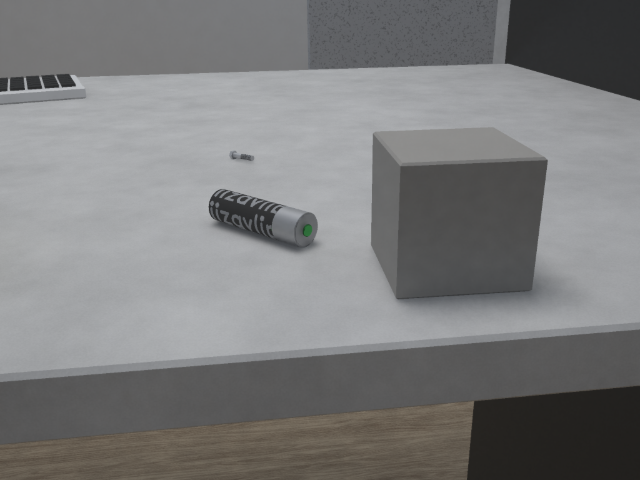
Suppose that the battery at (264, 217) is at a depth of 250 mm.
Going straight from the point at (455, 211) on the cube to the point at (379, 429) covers 1138 mm.
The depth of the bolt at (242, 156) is 370 mm.
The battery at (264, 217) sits 250 mm from the camera.
